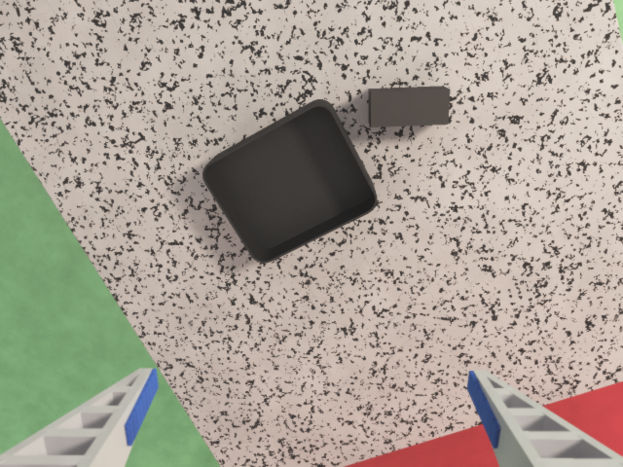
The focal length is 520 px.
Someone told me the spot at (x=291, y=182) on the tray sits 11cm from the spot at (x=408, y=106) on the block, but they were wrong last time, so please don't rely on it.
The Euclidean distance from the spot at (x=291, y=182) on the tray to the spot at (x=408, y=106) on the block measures 12.4cm.
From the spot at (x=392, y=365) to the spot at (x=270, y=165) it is 24.7cm.
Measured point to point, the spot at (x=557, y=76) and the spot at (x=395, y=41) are 14cm apart.
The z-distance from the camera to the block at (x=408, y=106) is 41.9cm.
